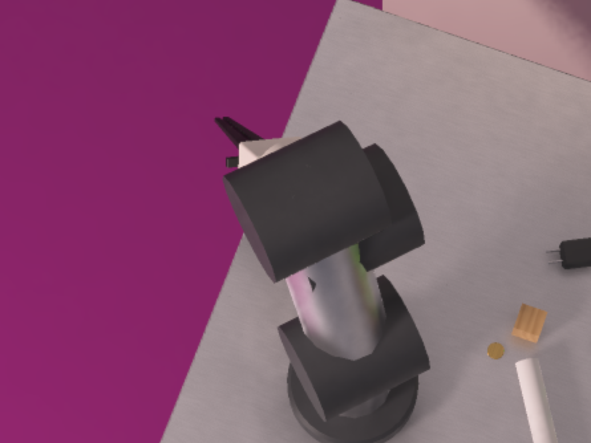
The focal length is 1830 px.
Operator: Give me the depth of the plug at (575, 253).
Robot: approximately 1.95m
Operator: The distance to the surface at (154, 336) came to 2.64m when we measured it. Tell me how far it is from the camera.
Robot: 2.64m
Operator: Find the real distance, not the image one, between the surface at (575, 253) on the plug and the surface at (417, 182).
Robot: approximately 0.19m
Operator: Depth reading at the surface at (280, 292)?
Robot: approximately 1.96m
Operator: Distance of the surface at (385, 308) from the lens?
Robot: approximately 1.72m
